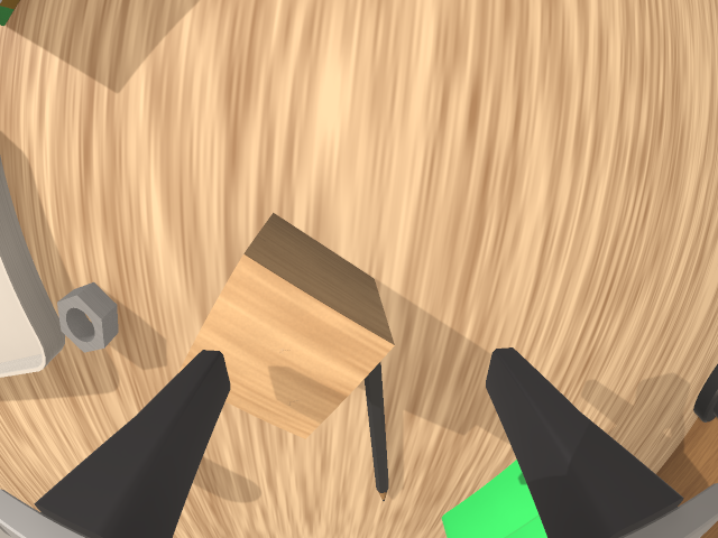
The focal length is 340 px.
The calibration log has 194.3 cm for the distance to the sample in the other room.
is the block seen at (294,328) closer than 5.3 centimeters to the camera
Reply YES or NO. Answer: NO
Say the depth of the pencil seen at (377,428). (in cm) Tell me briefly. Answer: Roughly 14.9 centimeters.
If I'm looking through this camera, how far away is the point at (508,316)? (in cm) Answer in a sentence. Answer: The depth is 14 centimeters.
